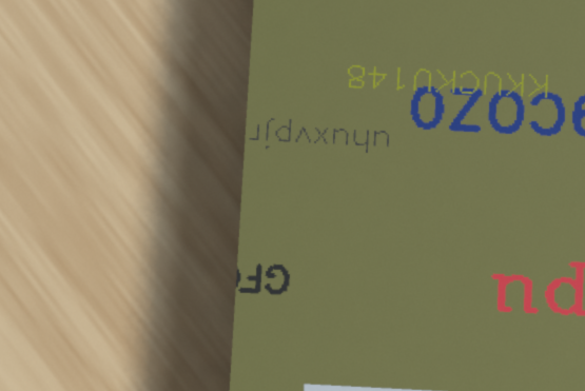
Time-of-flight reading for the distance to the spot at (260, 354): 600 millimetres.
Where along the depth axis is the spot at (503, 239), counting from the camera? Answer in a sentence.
The range from the camera to the spot at (503, 239) is 605 millimetres.
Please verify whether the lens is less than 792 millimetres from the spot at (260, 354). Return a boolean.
True
